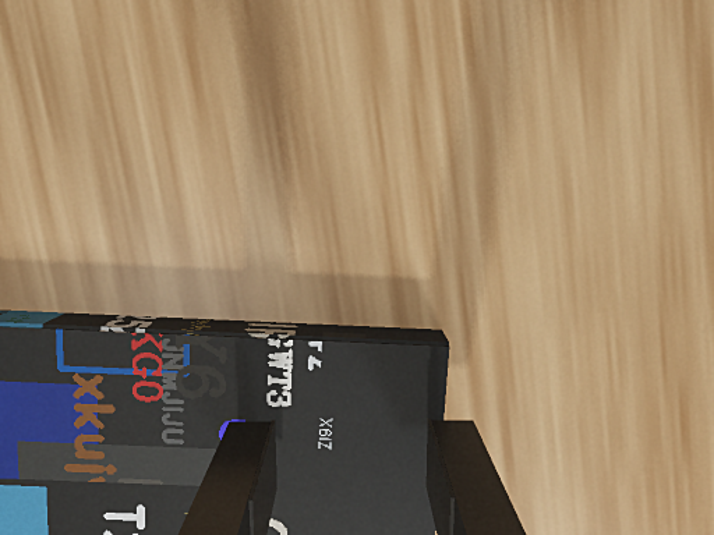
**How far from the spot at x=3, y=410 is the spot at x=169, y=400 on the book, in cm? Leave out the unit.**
4.5

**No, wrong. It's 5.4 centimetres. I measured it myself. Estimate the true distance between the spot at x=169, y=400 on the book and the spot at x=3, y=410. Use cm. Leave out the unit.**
5.4

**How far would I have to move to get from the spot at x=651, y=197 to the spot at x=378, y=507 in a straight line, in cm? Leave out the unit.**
14

